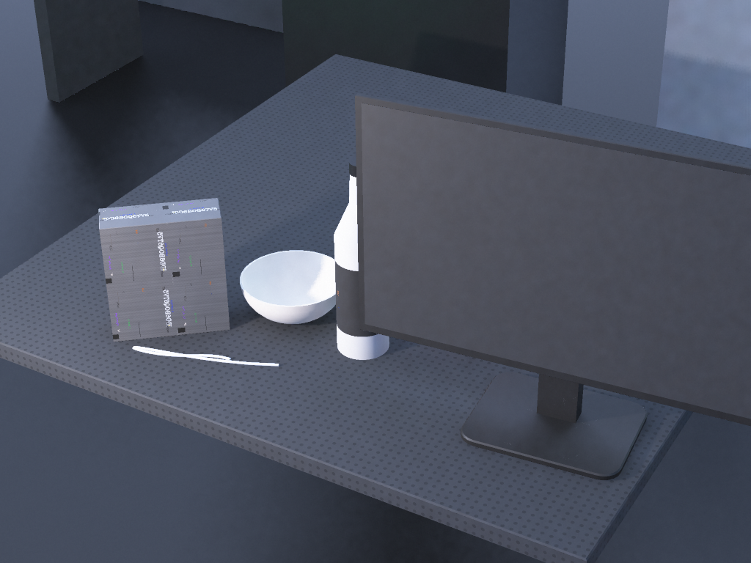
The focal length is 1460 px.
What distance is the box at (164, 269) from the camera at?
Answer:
2.1 m
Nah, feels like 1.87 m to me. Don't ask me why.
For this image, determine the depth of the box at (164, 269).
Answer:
2.1 m
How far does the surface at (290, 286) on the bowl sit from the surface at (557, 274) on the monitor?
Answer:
0.55 m
